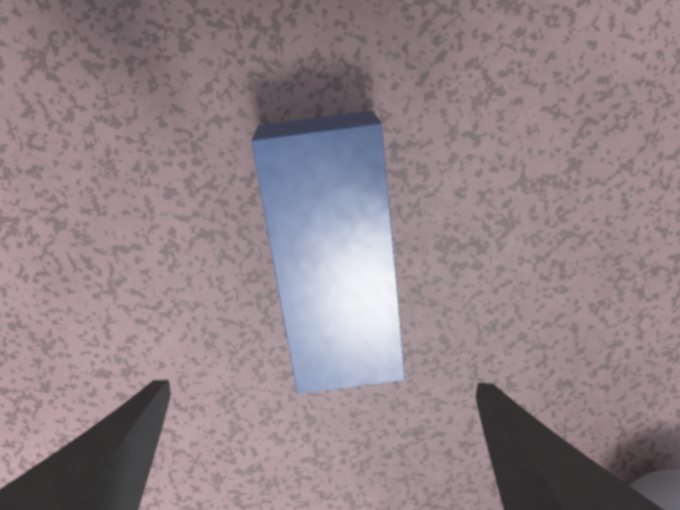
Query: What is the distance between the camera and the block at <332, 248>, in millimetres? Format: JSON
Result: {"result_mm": 181}
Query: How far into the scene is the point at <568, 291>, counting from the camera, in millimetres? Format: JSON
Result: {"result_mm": 223}
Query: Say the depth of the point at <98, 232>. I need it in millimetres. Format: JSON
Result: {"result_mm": 202}
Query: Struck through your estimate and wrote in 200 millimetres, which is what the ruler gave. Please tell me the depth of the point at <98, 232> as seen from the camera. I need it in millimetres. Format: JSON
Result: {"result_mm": 200}
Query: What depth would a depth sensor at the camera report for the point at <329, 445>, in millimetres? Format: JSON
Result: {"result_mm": 243}
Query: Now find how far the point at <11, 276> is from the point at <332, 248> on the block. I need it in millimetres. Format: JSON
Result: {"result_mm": 122}
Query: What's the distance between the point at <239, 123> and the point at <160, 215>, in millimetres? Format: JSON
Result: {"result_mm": 44}
